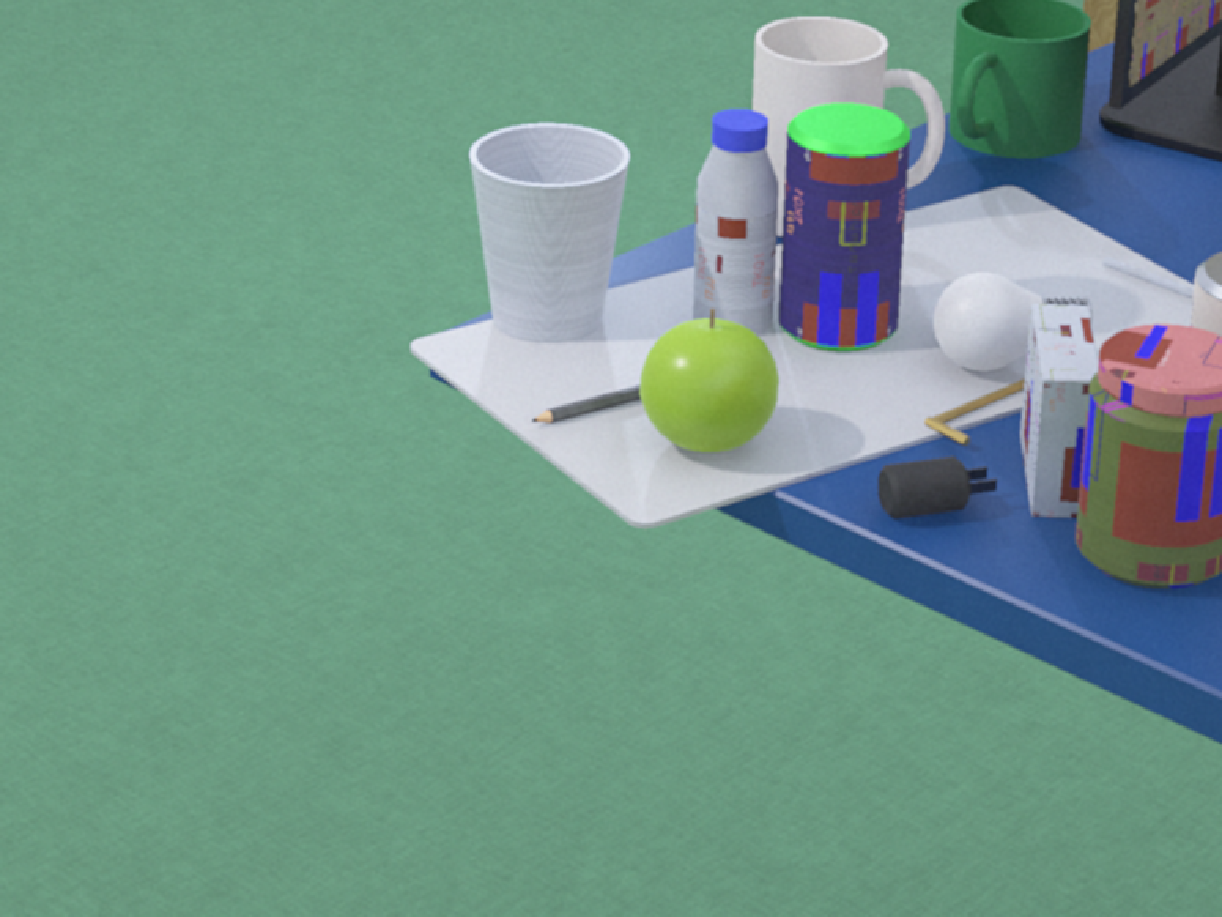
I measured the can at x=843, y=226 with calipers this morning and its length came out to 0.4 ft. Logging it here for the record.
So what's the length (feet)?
0.4 ft
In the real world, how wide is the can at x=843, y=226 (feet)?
0.2 ft
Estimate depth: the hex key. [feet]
4.9 ft
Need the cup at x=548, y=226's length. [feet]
0.4 ft
